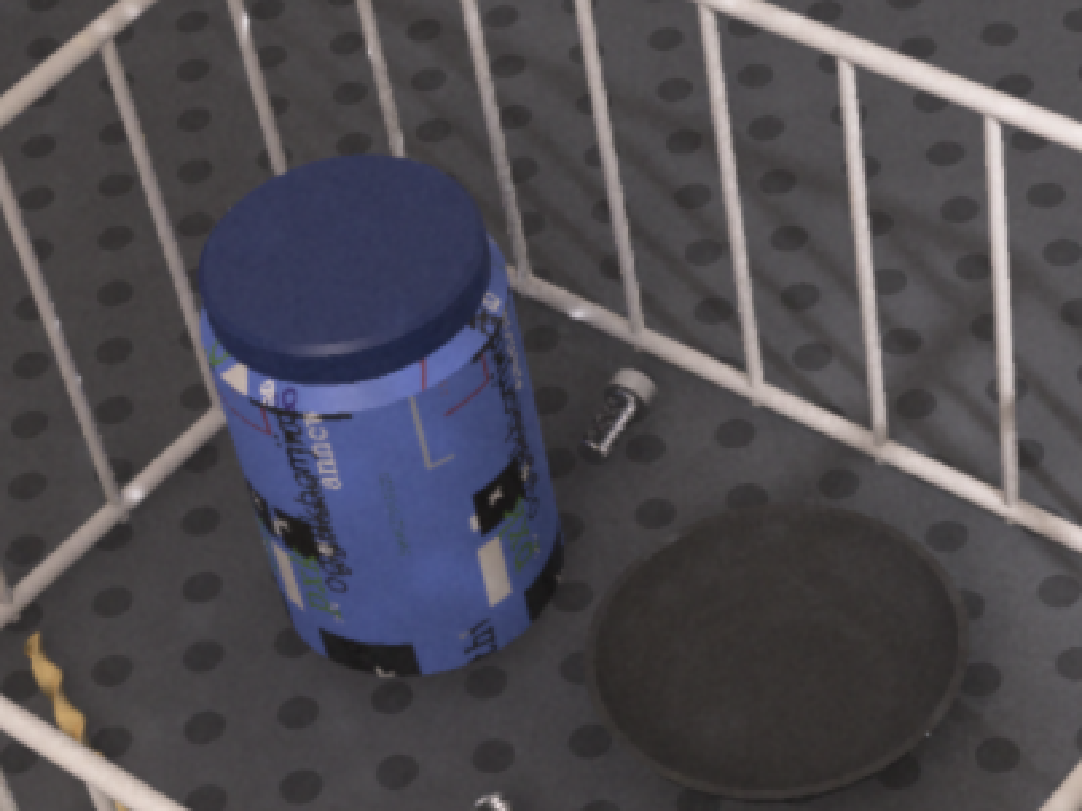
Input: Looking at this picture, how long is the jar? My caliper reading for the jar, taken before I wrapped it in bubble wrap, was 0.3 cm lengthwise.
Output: I think there's been a mix-up: it looks like 15 cm, not 0.3 cm.
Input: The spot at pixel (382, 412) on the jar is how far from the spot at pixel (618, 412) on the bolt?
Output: 14.7 cm
